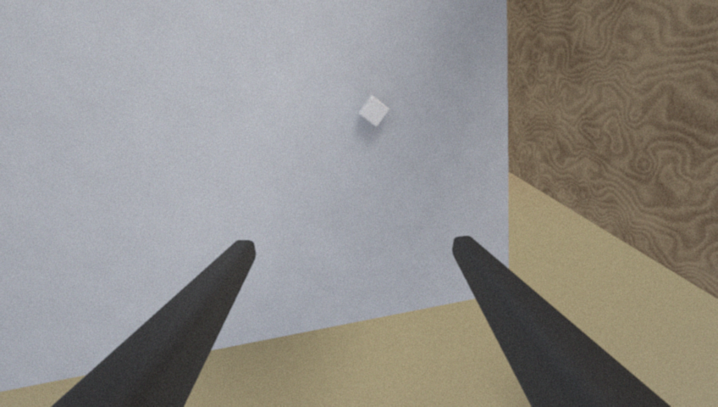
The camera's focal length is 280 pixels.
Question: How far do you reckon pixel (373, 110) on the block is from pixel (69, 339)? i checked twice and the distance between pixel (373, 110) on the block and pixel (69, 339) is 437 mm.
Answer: 437 mm

